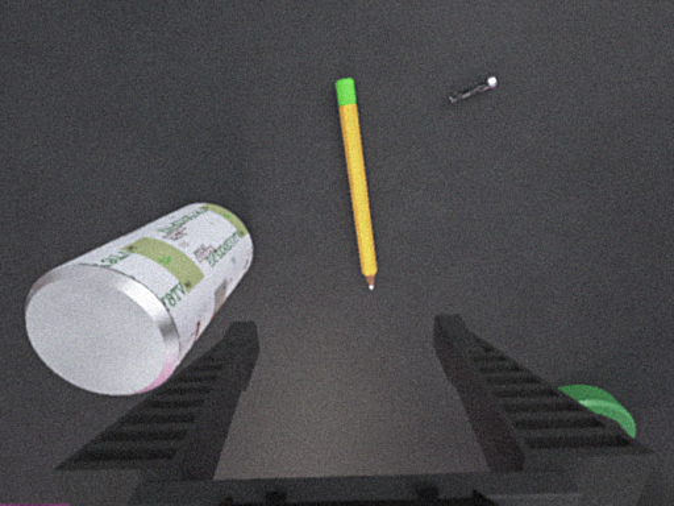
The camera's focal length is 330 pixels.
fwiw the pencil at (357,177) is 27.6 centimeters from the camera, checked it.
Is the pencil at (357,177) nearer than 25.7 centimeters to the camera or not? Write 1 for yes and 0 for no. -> 0
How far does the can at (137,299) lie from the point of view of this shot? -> 16.4 centimeters
